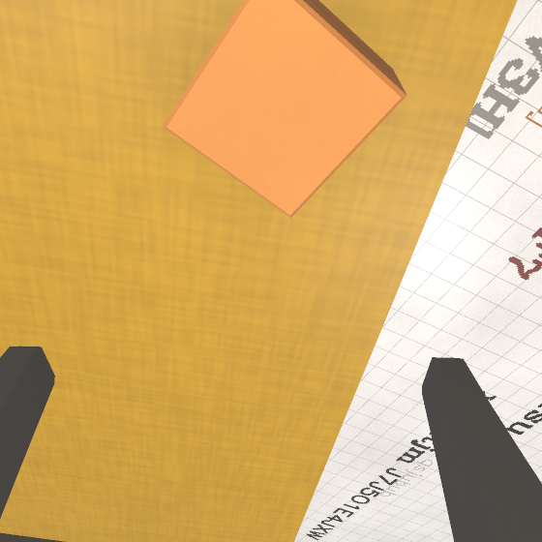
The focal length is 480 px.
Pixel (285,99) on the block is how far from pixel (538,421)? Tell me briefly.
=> Straight-line distance, pixel (285,99) on the block to pixel (538,421): 19.9 centimeters.
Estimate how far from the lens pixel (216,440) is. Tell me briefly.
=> The range from the camera to pixel (216,440) is 24.9 centimeters.
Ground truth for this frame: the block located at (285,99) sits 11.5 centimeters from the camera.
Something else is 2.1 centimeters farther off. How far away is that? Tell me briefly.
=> That comes to 13.6 centimeters.
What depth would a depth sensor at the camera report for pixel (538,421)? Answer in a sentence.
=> Relative to the camera, pixel (538,421) sits at a depth of 22.4 centimeters.
